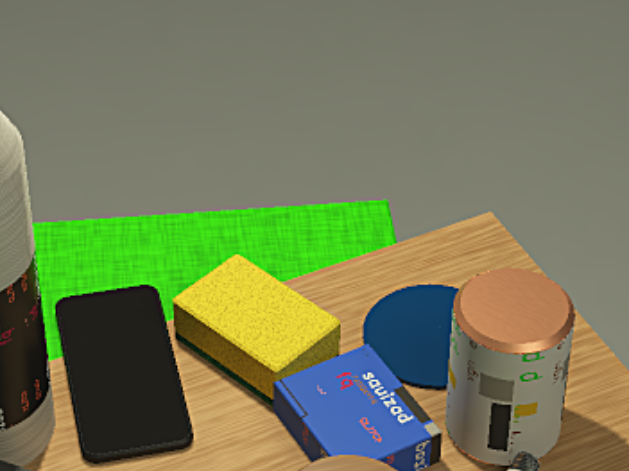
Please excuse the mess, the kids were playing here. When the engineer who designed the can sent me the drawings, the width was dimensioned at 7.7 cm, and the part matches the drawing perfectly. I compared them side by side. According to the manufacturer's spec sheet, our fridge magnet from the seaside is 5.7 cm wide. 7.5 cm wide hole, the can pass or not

No.

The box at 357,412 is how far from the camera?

It's 129.2 cm away.

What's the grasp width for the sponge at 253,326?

7.5 cm

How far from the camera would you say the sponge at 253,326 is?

The depth is 134.5 cm.

